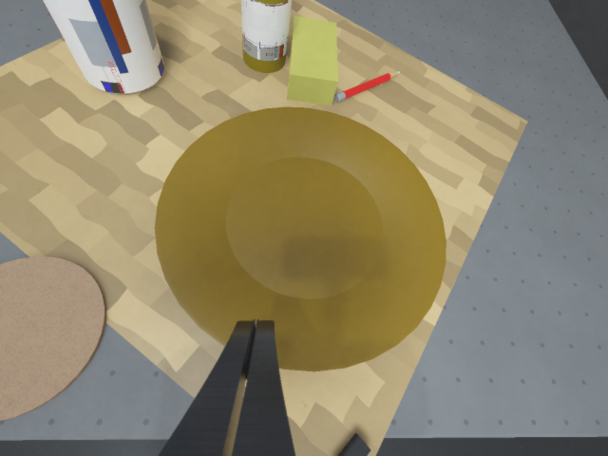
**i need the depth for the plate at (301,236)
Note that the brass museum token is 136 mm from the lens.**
Around 254 mm.

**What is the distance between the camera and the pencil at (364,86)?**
Estimated at 343 mm.

